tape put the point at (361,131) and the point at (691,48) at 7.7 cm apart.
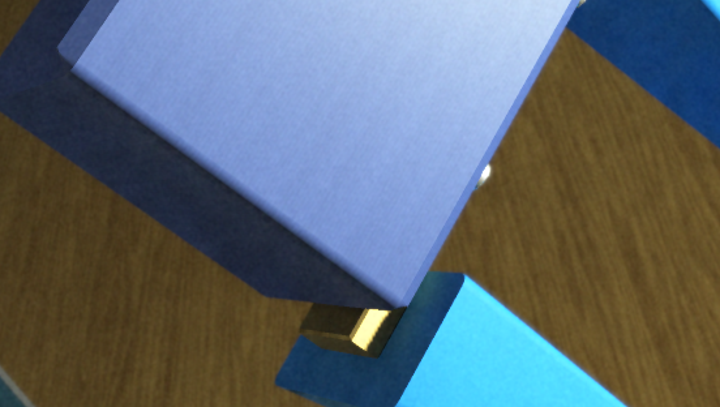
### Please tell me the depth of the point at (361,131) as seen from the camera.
18.6 cm

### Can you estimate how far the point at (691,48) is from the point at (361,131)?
7.7 cm

